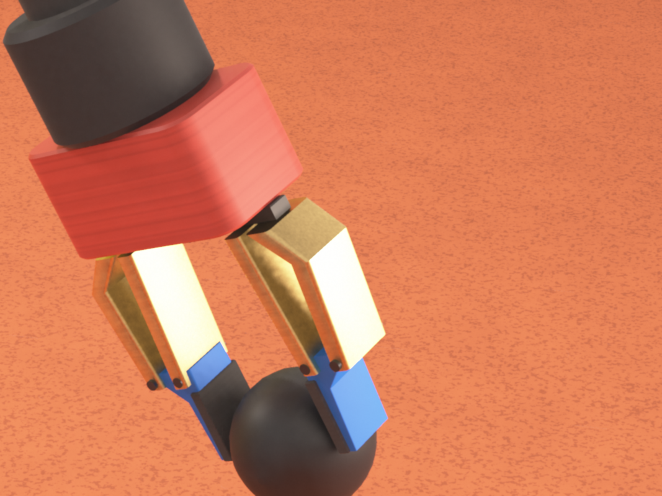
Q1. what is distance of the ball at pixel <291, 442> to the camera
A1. That's 83cm.

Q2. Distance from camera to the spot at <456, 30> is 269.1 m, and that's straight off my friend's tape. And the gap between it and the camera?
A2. It looks closer to 269.1cm, so I'd double-check that 269.1 m.

